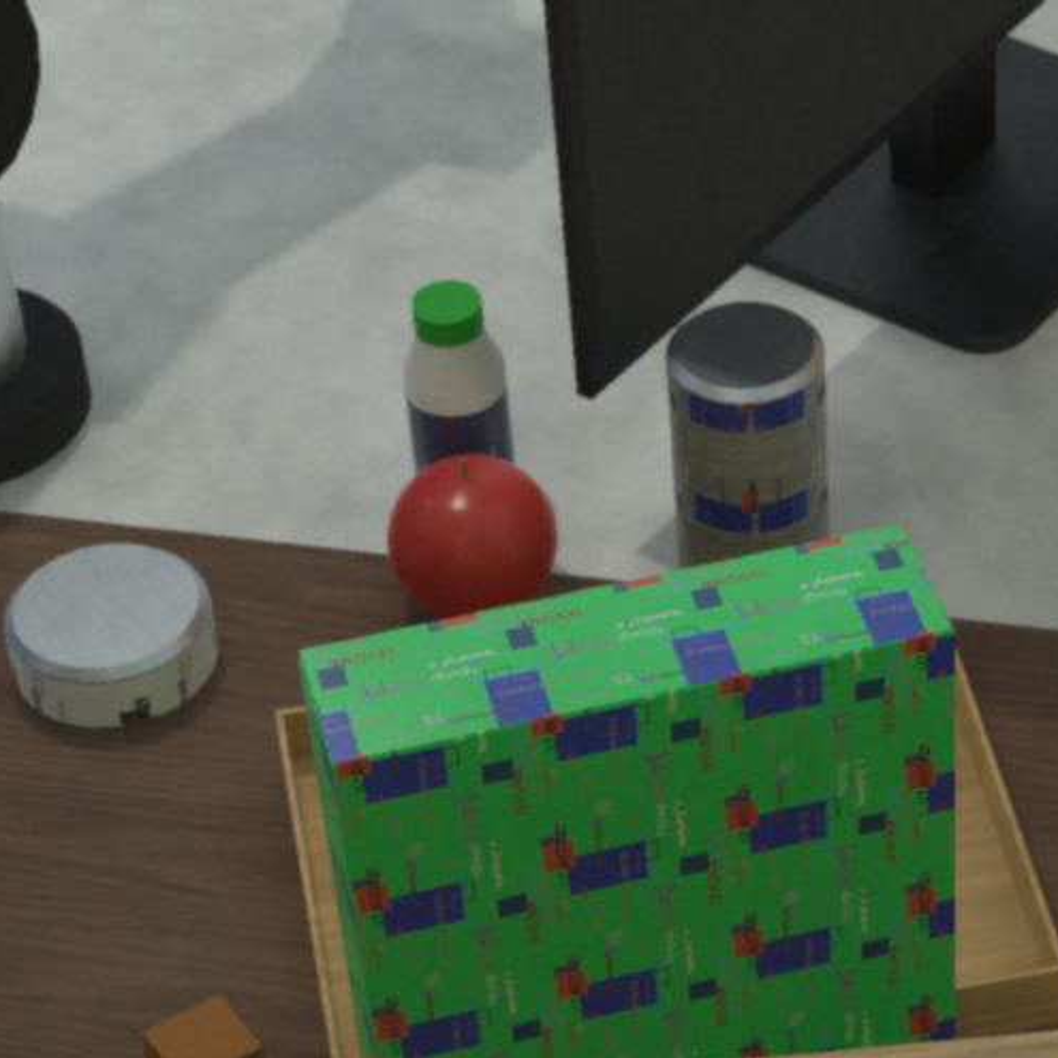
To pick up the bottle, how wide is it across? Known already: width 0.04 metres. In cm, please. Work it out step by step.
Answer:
Physical size ≈ 4.0 cm (given)
No estimate is needed, so the answer is 4.0 cm.
